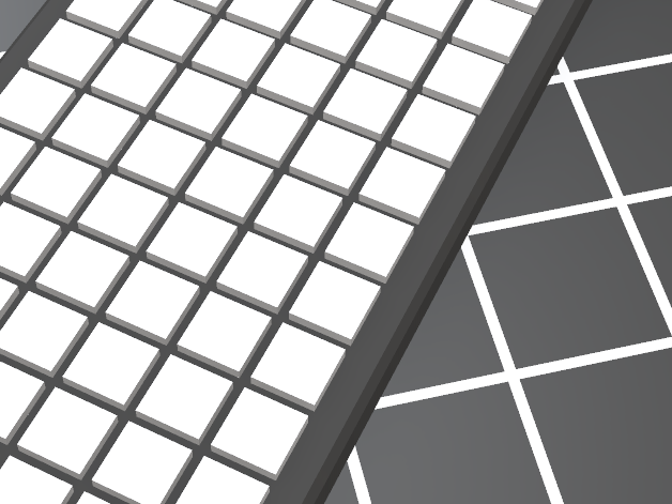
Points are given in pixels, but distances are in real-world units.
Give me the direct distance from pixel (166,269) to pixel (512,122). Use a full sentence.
From pixel (166,269) to pixel (512,122) it is 97 mm.
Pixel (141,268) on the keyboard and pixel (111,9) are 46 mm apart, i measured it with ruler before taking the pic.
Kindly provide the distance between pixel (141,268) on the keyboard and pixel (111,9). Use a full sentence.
Between pixel (141,268) on the keyboard and pixel (111,9), the distance is 46 mm.
